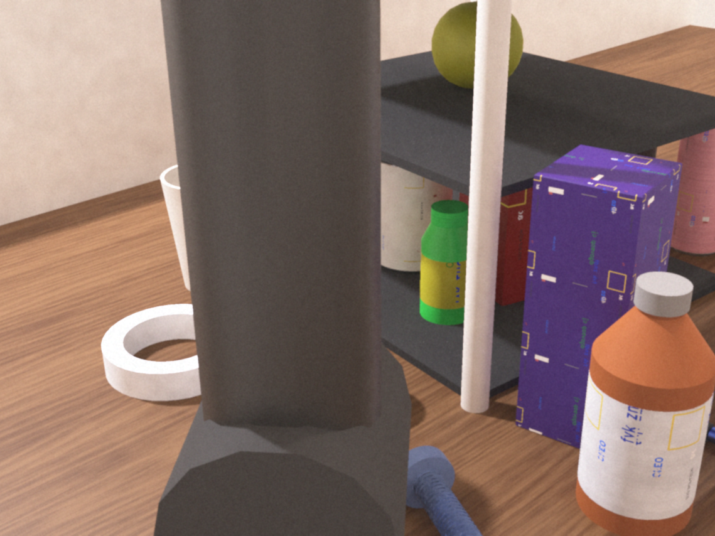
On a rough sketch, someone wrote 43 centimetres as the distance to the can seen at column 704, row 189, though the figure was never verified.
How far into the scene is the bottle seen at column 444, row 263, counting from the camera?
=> 74.7 centimetres
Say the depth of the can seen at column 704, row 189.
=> 86.8 centimetres
